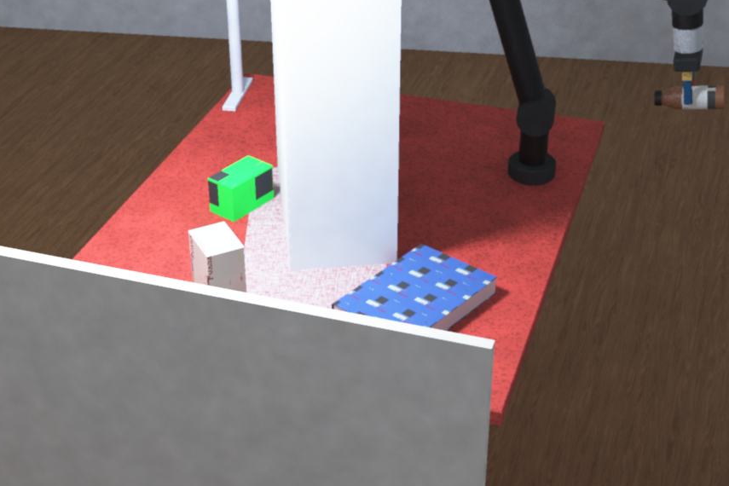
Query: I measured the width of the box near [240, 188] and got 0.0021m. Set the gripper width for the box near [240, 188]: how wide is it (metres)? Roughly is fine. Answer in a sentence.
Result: 0.0021m can't be right. It looks like about 0.1m.
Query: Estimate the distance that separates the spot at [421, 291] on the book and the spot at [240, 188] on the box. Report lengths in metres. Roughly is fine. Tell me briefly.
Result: 0.5m or so.
